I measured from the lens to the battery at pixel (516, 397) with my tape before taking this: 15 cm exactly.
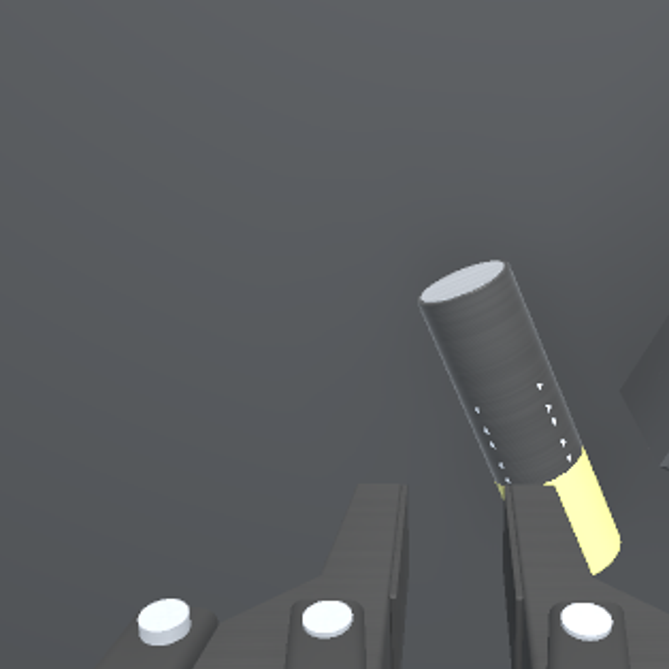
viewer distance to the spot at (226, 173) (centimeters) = 16.1
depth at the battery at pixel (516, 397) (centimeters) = 15
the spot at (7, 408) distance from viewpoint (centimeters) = 18.1
